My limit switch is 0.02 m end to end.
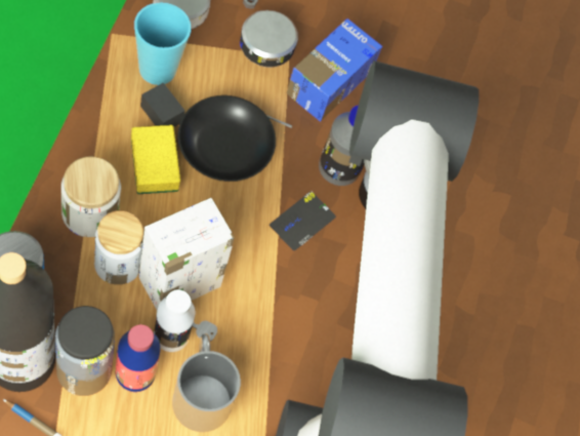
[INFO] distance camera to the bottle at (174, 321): 1.6 m
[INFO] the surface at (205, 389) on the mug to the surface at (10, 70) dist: 1.5 m
